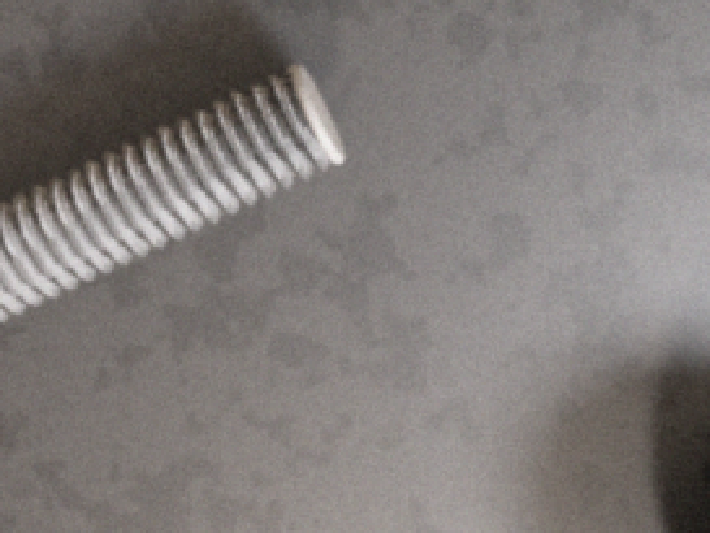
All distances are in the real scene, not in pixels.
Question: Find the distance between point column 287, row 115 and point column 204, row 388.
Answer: 6.7 centimetres.

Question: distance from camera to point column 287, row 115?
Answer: 24.6 centimetres.

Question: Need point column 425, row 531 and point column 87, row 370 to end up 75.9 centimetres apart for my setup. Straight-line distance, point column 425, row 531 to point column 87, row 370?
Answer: 7.5 centimetres.

